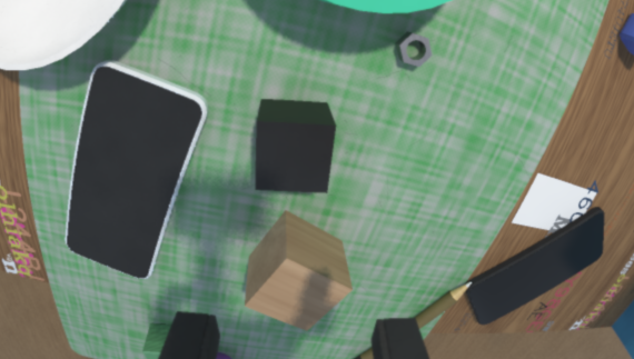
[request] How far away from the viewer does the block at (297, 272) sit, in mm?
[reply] 192
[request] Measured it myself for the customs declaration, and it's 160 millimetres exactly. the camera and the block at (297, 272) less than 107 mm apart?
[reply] No.
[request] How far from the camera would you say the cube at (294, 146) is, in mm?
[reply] 139
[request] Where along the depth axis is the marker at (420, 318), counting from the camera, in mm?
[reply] 233
